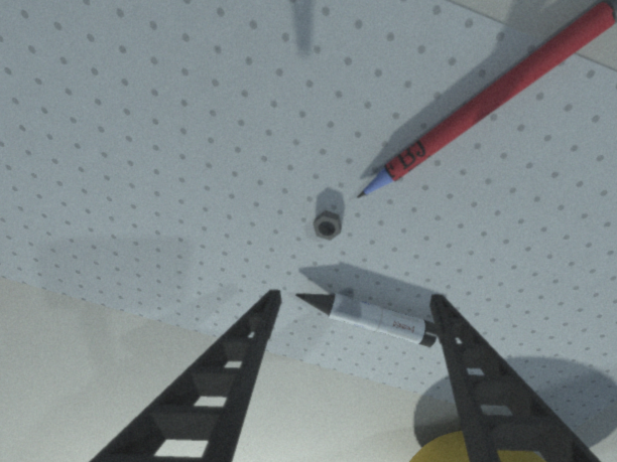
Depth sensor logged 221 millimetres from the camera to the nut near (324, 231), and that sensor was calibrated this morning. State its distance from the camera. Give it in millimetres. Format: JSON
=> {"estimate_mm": 221}
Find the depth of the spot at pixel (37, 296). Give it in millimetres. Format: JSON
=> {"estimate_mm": 337}
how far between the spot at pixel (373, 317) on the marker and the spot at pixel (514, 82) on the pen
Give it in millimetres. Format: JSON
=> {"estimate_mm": 184}
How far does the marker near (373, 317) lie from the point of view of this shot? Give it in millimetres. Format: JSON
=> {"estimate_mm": 237}
